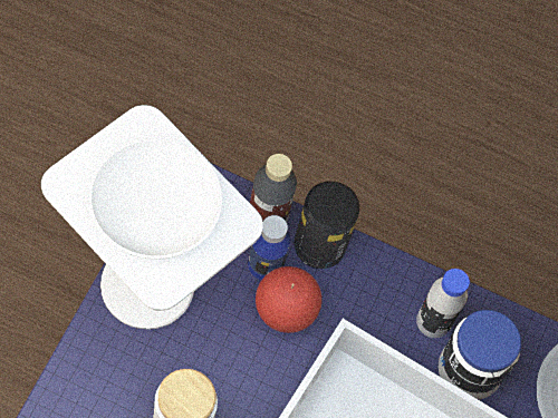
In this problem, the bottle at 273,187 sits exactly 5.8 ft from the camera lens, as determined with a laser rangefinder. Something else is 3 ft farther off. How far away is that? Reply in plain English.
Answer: That comes to 8.8 ft.
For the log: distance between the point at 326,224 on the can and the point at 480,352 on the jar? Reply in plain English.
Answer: I get 0.8 ft.
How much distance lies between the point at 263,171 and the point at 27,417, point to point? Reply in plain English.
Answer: 1.3 ft
